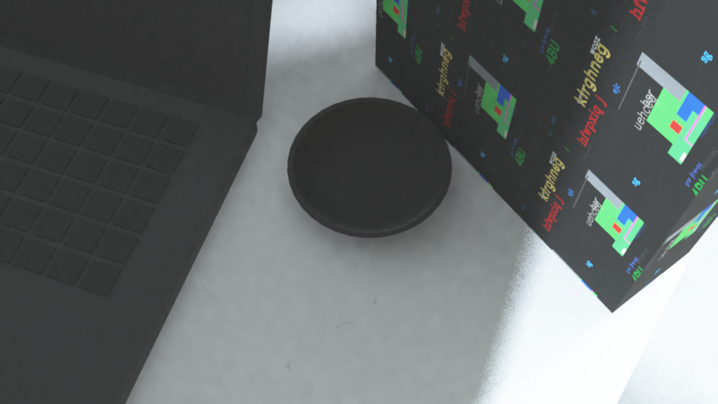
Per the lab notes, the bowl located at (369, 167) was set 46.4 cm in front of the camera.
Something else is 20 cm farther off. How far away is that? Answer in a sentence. Going by the figure you gave, it's 66.4 cm.
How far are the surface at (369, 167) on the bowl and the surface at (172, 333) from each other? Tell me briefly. Straight line: 13.9 cm.
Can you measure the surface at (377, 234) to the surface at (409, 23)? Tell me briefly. Straight line: 11.2 cm.
